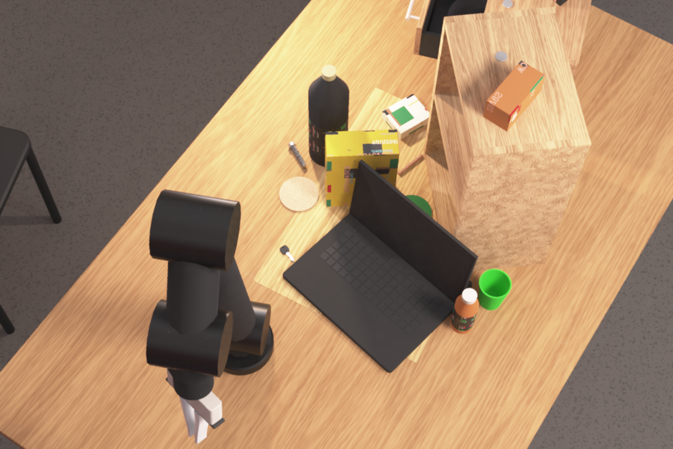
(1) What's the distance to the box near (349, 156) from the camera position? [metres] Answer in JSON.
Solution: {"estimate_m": 2.36}
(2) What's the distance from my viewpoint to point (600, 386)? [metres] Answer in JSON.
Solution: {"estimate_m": 3.29}
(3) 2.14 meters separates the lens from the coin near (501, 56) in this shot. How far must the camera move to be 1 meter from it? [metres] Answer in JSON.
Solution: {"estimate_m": 1.14}
